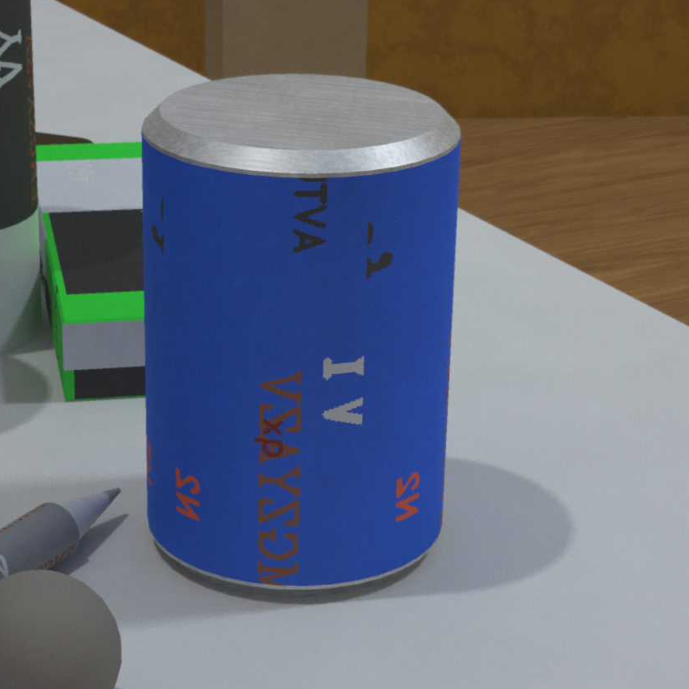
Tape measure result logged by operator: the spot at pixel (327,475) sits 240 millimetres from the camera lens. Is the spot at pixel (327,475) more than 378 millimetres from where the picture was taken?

No.

